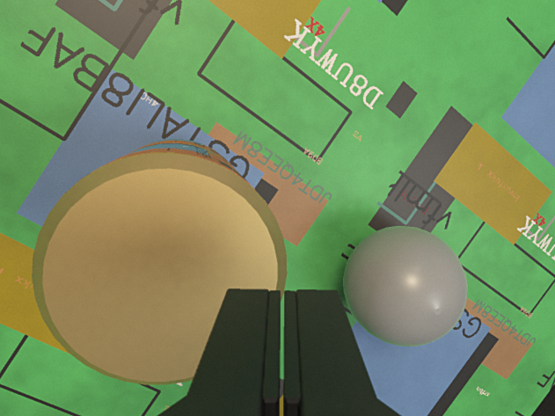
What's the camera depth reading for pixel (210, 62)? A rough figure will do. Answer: Roughly 8 in from the viewpoint.
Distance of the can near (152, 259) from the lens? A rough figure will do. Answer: I'd estimate 4 in.
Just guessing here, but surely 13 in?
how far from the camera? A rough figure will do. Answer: It's roughly 4 in from the lens.
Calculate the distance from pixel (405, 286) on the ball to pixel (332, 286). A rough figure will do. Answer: roughly 3 in
